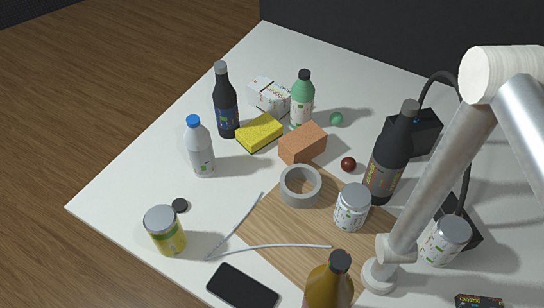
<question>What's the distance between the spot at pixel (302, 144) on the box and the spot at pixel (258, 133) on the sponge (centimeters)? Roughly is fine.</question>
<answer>13</answer>
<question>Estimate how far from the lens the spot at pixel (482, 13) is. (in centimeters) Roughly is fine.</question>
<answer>96</answer>
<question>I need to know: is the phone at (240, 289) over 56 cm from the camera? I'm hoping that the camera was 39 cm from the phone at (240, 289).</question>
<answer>Yep.</answer>
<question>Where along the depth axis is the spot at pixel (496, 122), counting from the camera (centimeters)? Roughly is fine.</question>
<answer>39</answer>
